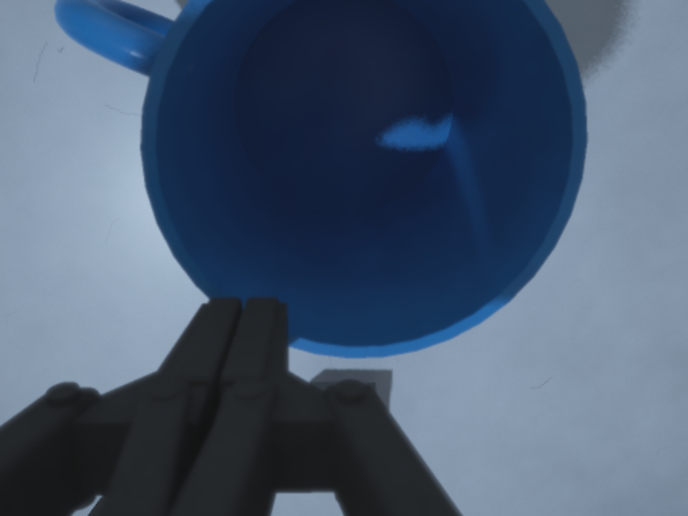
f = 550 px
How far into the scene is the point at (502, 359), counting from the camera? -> Relative to the camera, the point at (502, 359) sits at a depth of 10.2 inches.
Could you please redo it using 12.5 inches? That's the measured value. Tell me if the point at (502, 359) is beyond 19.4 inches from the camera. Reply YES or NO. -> NO
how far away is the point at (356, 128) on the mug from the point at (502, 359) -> Measured point to point, the point at (356, 128) on the mug and the point at (502, 359) are 6.2 inches apart.
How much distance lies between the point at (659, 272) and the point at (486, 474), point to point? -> The distance from the point at (659, 272) to the point at (486, 474) is 6.2 inches.
